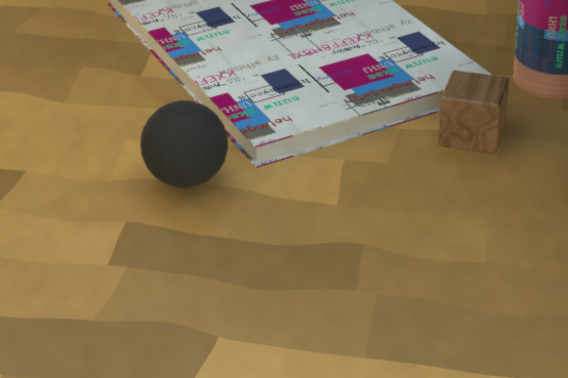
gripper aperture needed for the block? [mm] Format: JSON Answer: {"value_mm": 33}
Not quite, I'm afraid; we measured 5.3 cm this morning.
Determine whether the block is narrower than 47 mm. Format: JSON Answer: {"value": false}
